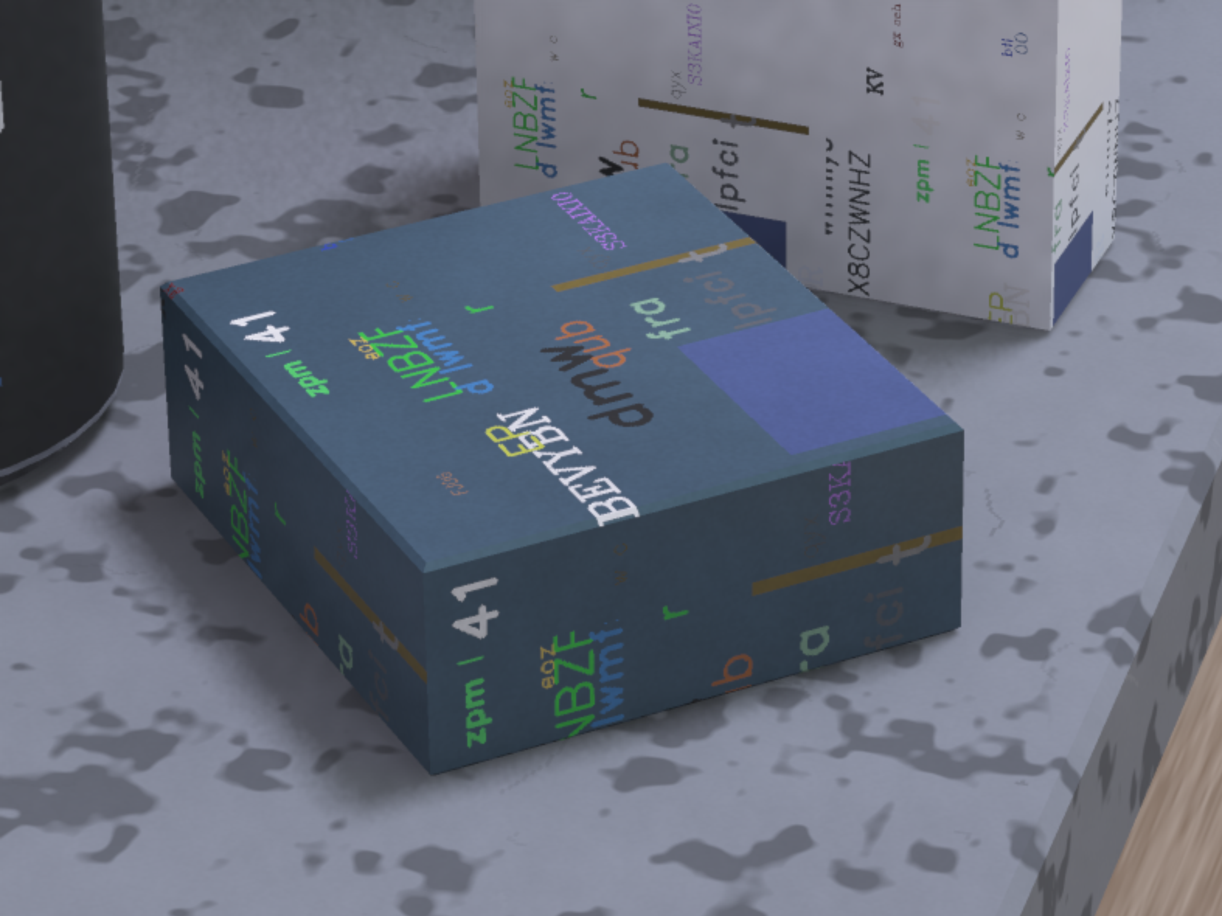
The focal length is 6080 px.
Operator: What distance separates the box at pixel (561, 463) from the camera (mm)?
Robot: 713 mm
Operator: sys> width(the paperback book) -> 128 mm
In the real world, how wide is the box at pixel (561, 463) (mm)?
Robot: 88 mm
